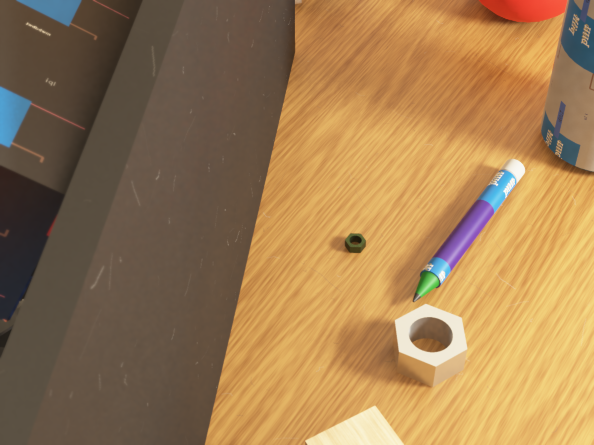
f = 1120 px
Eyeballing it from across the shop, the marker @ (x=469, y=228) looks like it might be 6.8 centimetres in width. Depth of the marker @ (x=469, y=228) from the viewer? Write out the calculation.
True size ≈ 1.2 cm
Edge pixels: (457, 225), (475, 238)
Size in pixels = √((475 − 457)² + (238 − 225)²) = 22 px
Depth = focal length × true size ÷ size in pixels = 1120 × 1.2 ÷ 22 = 61.1 cm
